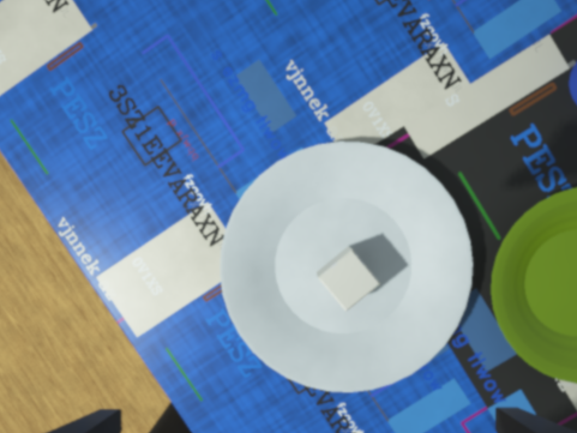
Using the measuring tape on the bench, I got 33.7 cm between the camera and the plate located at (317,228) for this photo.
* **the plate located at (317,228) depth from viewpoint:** 33.7 cm
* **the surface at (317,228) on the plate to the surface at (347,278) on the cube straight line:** 5.4 cm
